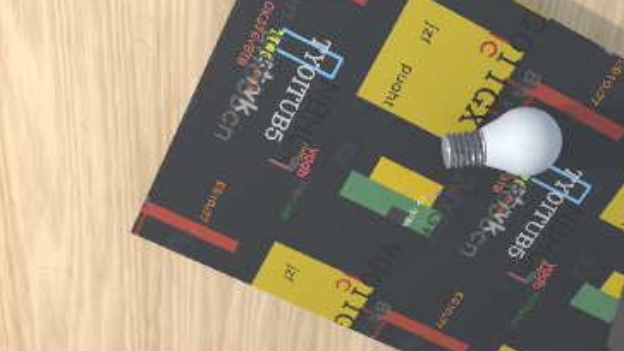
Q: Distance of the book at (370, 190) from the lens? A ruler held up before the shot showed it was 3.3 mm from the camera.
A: About 263 mm, going by the photo. Is 3.3 mm a typo?
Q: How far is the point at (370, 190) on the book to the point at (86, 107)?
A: Straight line: 123 mm.
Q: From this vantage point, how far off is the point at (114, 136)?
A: 266 mm from the camera.
